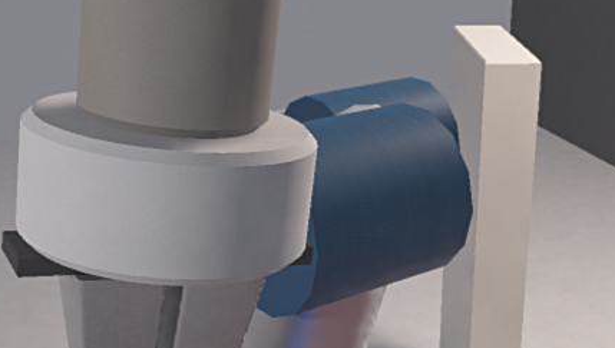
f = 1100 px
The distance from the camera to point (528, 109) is 2235 mm.
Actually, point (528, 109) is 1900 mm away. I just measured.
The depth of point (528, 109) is 1900 mm.
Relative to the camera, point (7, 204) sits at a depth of 3563 mm.
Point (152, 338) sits 264 mm from the camera.
